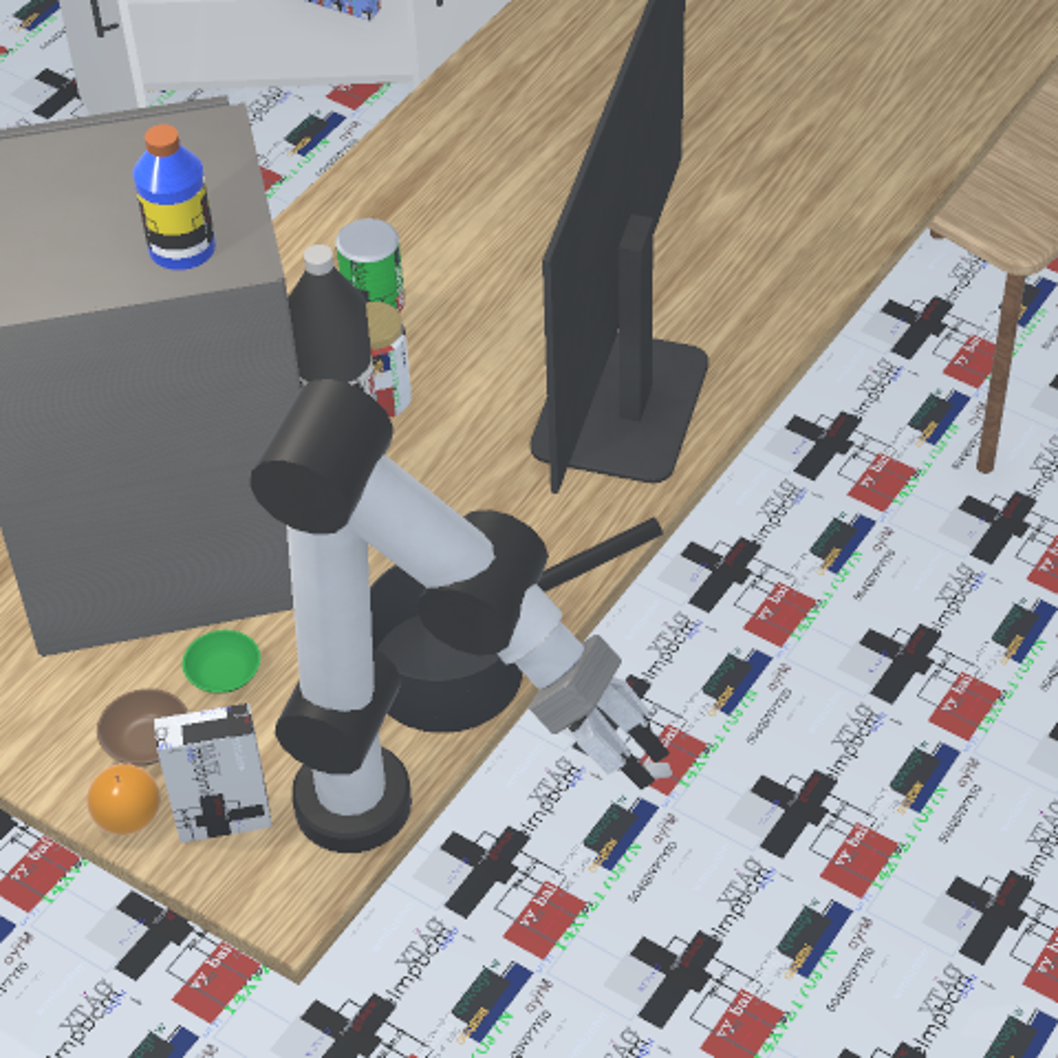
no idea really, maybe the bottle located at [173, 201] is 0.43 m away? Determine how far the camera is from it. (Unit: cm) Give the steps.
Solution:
Actual span ≈ 6.2 cm
Opposite edges: (139, 204), (206, 190)
Span in pixels = √((206 − 139)² + (204 − 190)²) = 68 px
Focal length ≈ 2510 px
Depth = focal length × actual span ÷ span in pixels = 2510 × 6.2 ÷ 68 = 228.9 cm
